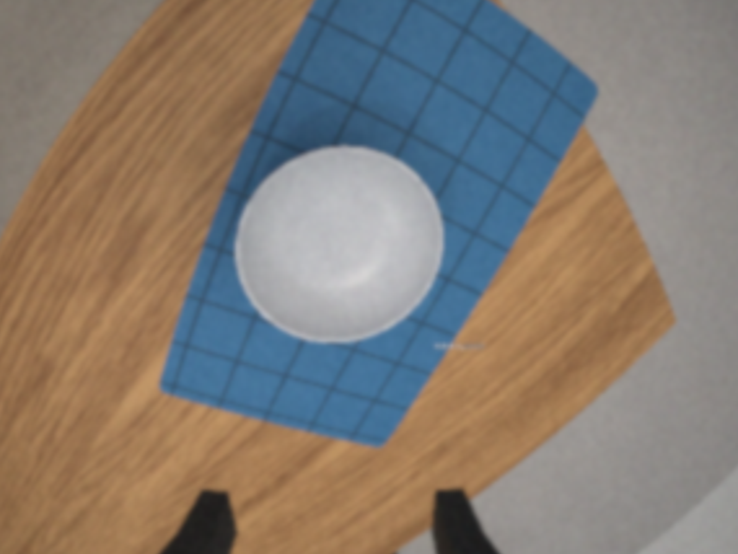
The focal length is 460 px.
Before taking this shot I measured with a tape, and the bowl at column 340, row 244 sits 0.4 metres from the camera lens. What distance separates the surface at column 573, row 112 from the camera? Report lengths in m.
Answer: 0.394 metres
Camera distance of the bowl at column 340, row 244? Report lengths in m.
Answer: 0.4 metres
